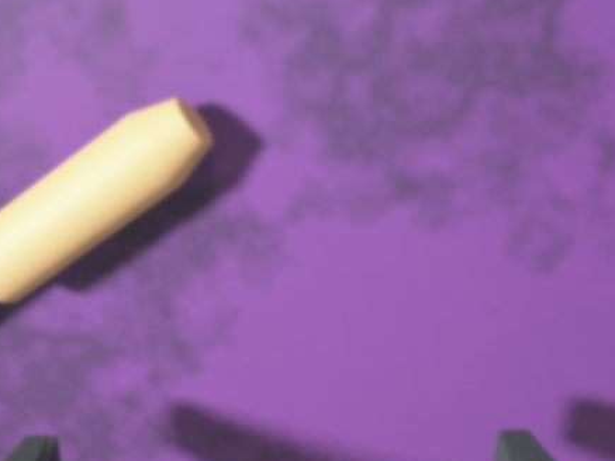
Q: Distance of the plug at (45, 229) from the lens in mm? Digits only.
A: 99
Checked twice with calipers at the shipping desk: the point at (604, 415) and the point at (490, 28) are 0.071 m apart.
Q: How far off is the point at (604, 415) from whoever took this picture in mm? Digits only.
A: 131
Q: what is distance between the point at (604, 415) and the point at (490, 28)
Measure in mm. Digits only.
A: 71
